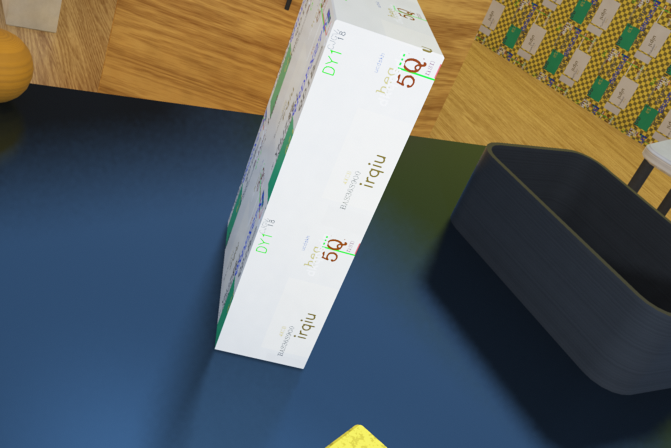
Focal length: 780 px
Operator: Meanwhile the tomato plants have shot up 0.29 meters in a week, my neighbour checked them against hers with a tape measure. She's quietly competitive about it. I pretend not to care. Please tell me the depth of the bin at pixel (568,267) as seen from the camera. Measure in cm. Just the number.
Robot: 62
